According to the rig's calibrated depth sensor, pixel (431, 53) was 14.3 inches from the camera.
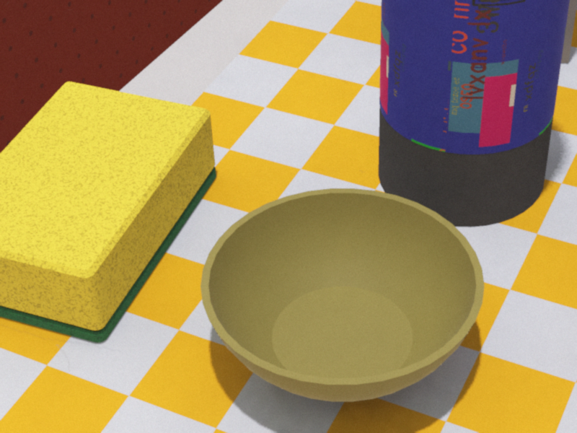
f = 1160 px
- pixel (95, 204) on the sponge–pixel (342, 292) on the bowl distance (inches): 3.3
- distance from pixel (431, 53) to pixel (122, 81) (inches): 22.9
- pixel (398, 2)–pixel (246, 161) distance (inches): 4
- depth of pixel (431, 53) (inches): 14.3
